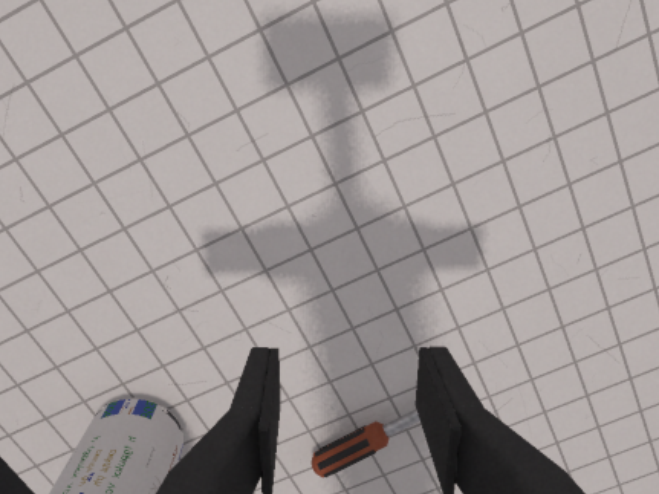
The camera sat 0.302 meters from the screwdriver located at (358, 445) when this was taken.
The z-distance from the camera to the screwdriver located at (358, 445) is 0.302 meters.
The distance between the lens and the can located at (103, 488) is 0.232 meters.
